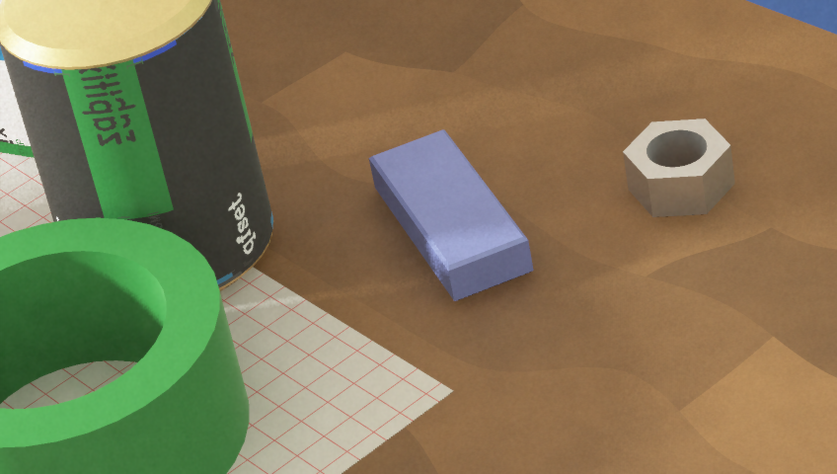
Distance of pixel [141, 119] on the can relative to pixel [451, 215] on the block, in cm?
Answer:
about 11.4 centimetres
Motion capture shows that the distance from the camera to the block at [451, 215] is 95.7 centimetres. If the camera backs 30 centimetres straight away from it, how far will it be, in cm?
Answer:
125.7 centimetres
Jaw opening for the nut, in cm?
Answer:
about 3.6 centimetres
